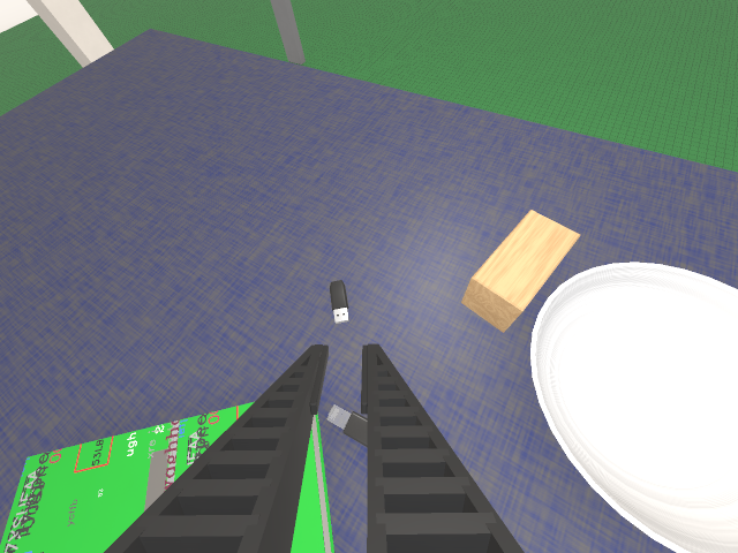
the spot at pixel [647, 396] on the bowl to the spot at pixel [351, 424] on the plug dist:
210 mm
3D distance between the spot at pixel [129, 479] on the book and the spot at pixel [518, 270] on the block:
304 mm
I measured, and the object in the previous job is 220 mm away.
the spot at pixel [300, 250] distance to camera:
309 mm
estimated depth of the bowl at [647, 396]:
213 mm
